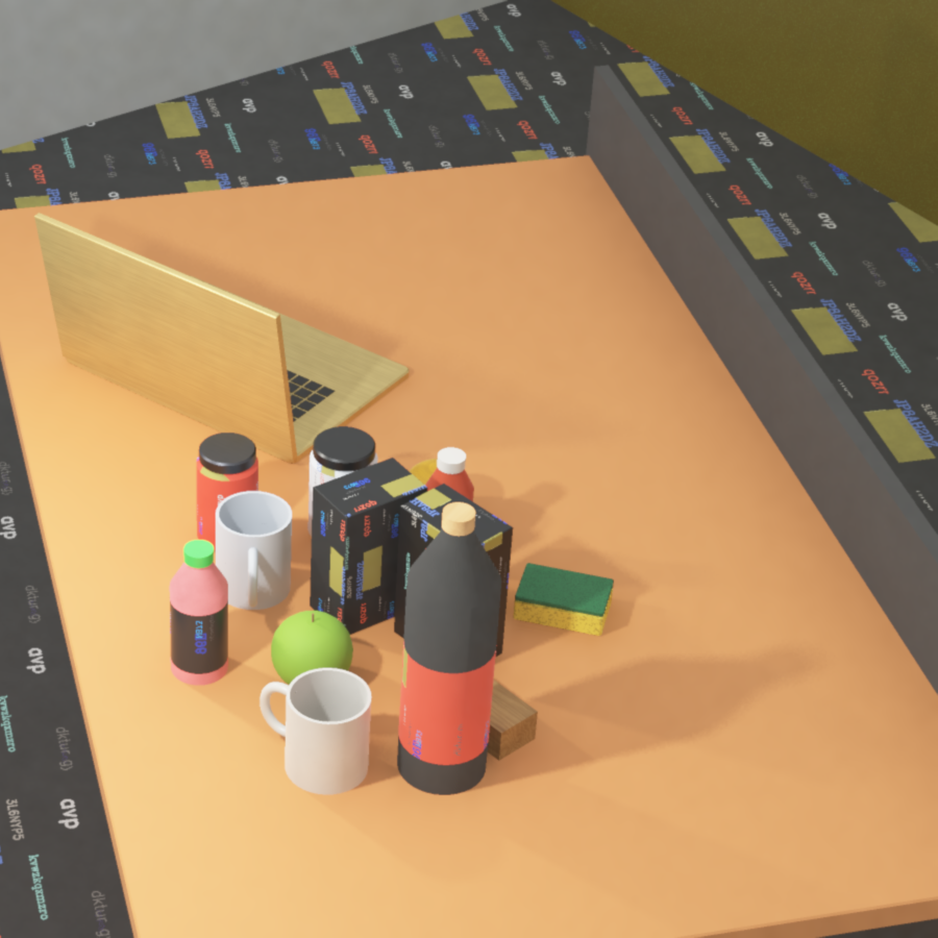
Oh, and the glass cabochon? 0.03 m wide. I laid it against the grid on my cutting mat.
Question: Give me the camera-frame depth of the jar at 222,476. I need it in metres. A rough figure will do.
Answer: 2.7

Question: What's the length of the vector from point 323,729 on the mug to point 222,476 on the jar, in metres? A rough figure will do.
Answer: 0.4

